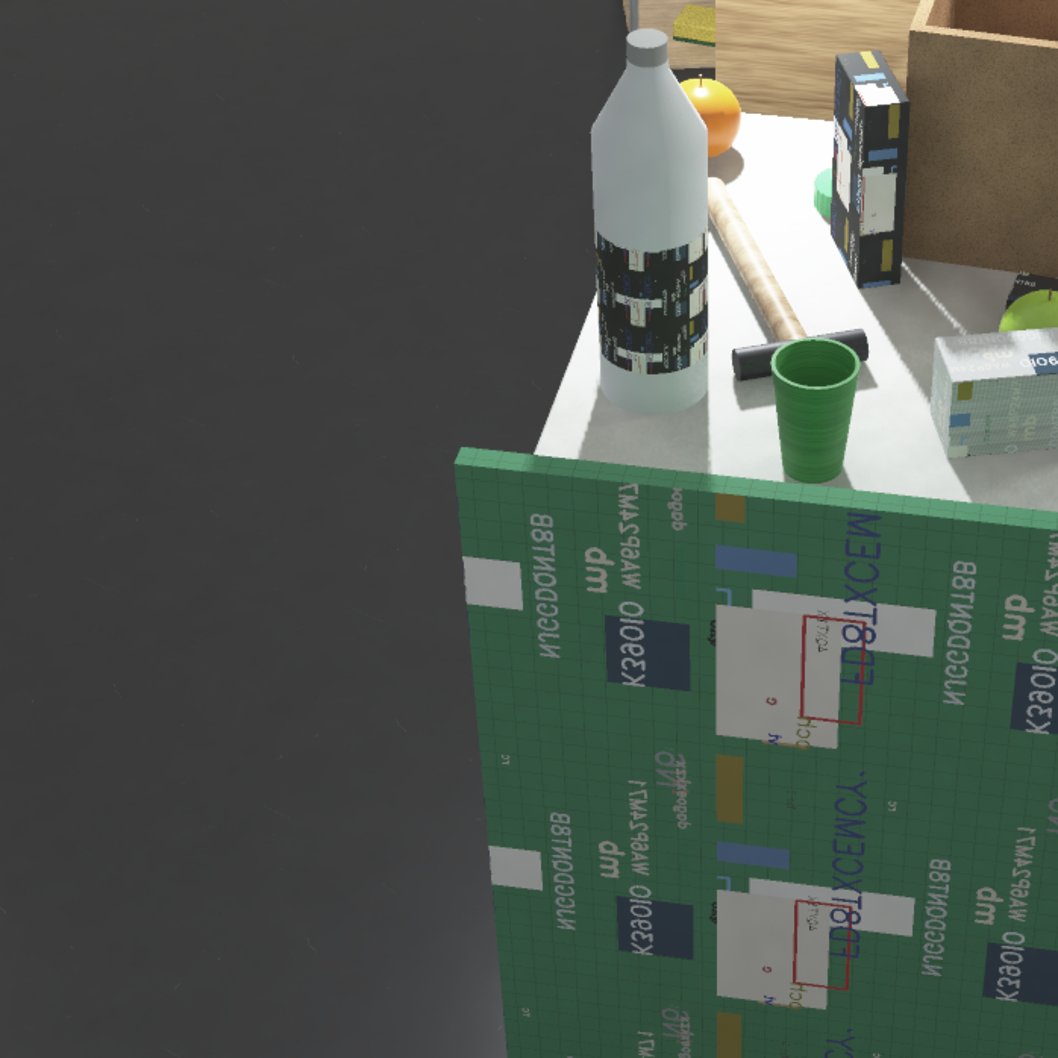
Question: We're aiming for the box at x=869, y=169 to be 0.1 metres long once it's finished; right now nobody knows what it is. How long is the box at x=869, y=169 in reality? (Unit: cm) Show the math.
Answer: Distance from the camera ≈ 207.4 cm
Edge pixels: (866, 287), (873, 51)
Size in the image = √((873 − 866)² + (287 − 51)²) = 236 px
Focal length ≈ 2440 px
True size = distance from the camera × size in the image ÷ focal length = 207.4 × 236 ÷ 2440 = 20.1 cm
